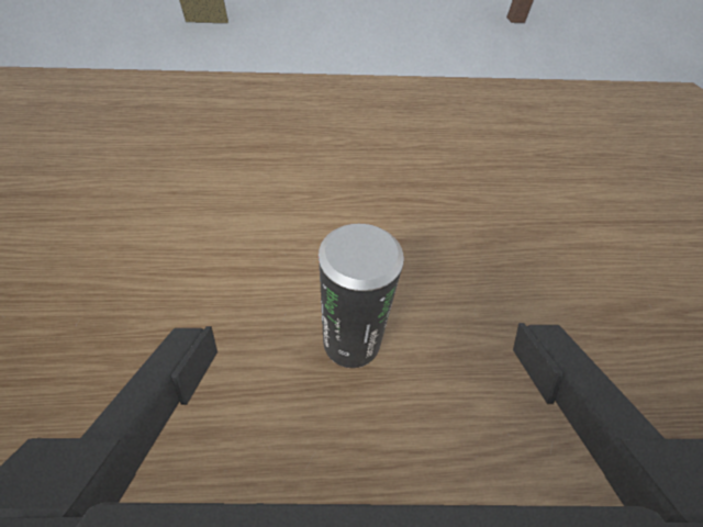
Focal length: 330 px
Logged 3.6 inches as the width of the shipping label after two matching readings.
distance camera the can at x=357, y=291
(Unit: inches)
7.6
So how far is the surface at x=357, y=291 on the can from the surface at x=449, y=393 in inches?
6.1
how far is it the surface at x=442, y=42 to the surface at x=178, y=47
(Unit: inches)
71.5
